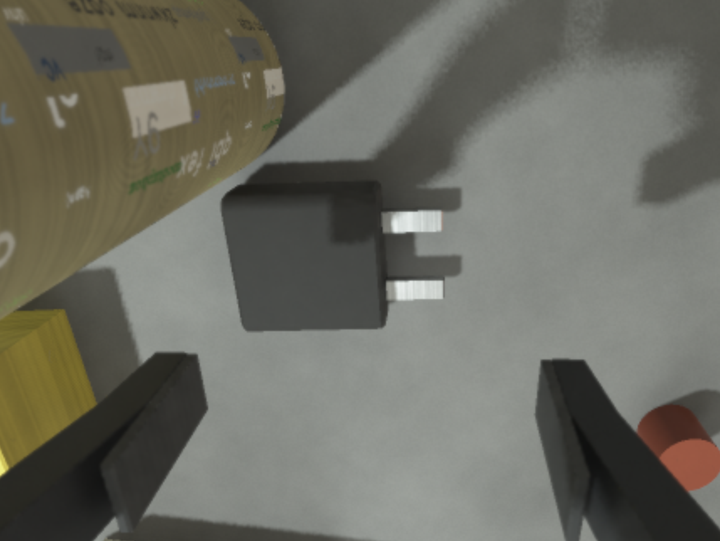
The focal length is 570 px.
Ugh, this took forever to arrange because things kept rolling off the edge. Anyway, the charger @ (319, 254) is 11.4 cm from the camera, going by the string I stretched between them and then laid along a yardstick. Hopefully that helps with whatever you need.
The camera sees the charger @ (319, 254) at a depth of 11.4 cm.
